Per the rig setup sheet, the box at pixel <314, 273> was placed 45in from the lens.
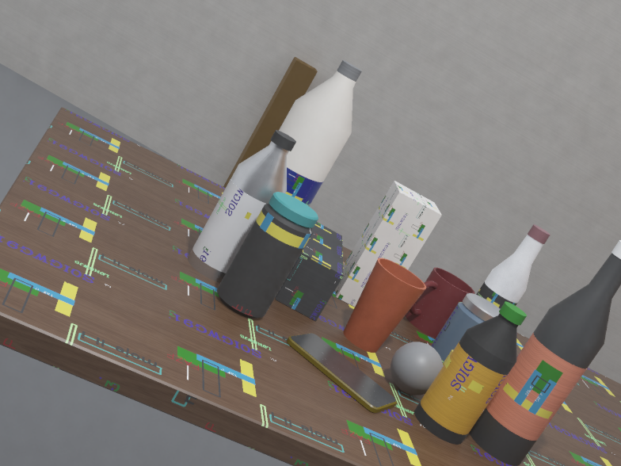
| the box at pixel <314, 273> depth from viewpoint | 45in. |
